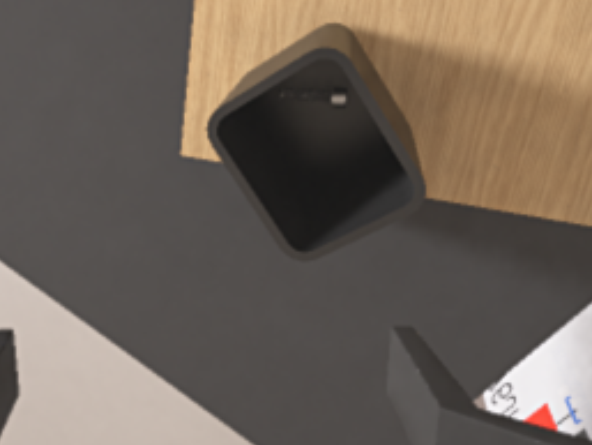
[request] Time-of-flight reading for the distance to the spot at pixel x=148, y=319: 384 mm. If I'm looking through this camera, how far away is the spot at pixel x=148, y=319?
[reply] 384 mm
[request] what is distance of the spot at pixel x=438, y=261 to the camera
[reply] 350 mm
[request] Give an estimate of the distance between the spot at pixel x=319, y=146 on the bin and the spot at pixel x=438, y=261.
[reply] 87 mm
